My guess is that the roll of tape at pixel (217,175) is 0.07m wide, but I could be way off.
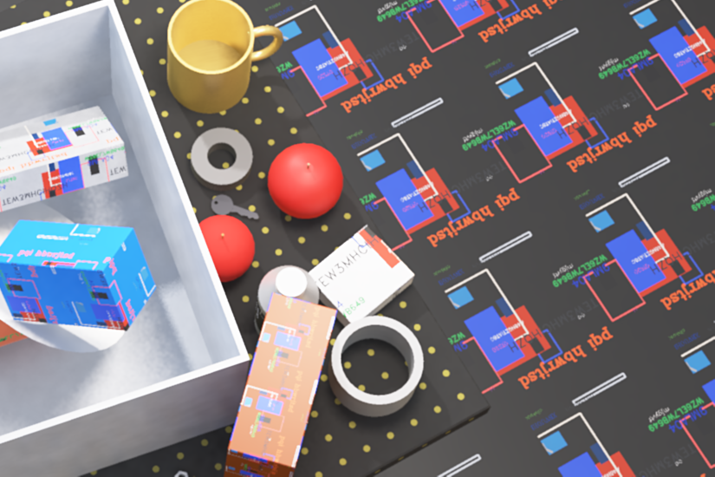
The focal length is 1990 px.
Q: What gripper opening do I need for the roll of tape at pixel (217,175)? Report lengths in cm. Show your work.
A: Depth ≈ 215.5 cm
Edges: (191, 159), (251, 159)
Span in pixels = 251 - 191 = 60 px
Actual span = depth × span in pixels / focal length = 215.5 × 60 / 1990 = 6.5 cm
